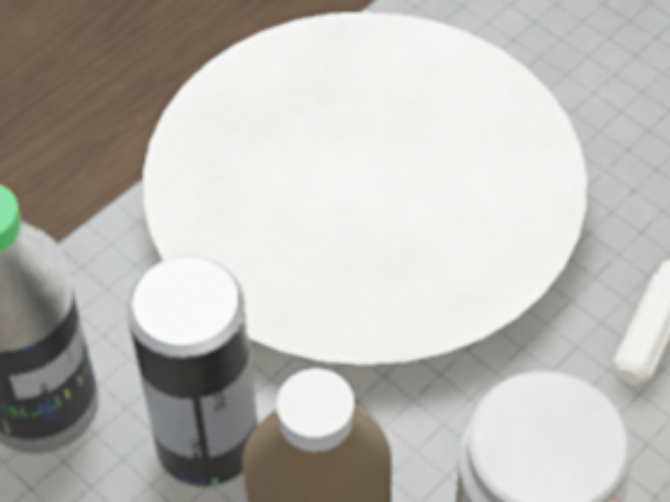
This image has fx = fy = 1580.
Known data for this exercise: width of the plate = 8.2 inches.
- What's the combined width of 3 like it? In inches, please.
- 24.6 inches
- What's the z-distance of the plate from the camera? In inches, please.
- 30.5 inches
